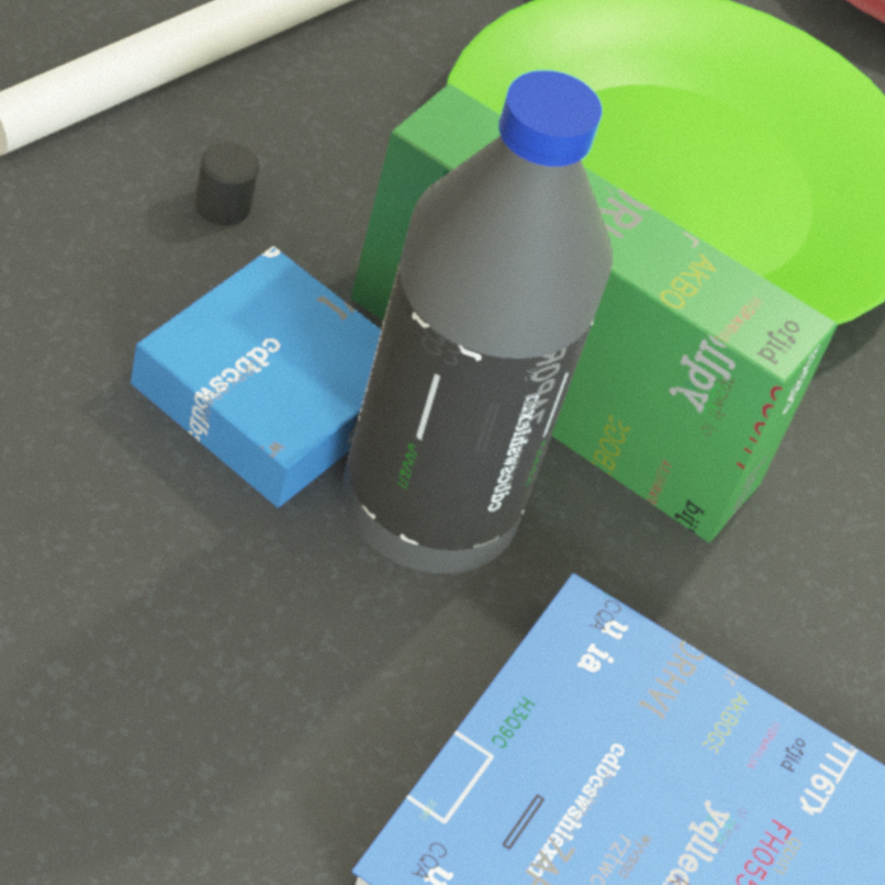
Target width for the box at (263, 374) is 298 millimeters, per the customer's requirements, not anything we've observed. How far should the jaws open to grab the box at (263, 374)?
81 millimeters.

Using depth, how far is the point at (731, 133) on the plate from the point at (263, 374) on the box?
277 millimeters.

